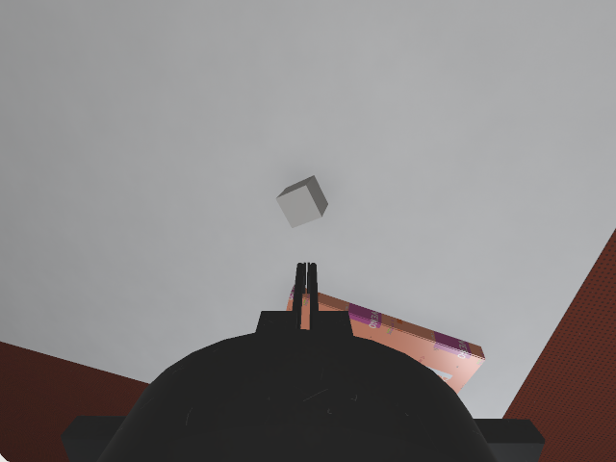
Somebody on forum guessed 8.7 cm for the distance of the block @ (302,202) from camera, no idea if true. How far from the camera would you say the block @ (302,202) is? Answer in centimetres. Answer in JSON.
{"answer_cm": 23.8}
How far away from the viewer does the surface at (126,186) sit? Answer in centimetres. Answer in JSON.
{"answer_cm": 31.6}
